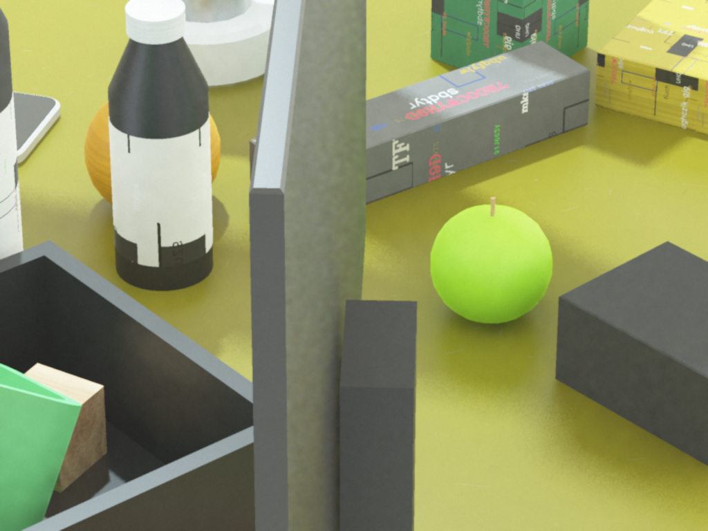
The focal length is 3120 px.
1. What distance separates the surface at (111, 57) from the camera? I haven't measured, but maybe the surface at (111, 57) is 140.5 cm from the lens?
185.7 cm.
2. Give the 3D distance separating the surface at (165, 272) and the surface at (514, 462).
23.4 cm.
